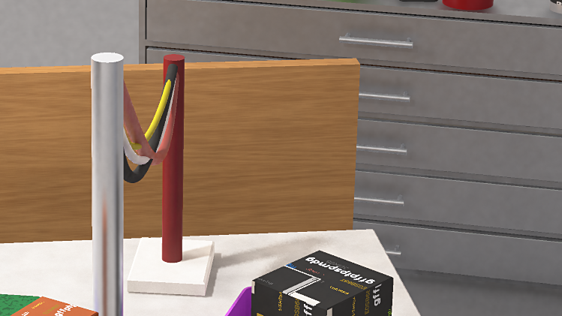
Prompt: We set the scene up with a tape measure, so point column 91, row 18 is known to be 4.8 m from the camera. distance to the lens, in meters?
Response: 4.8 m

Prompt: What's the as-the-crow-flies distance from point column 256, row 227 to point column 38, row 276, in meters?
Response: approx. 0.33 m

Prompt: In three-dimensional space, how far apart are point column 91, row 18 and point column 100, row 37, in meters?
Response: approx. 0.16 m

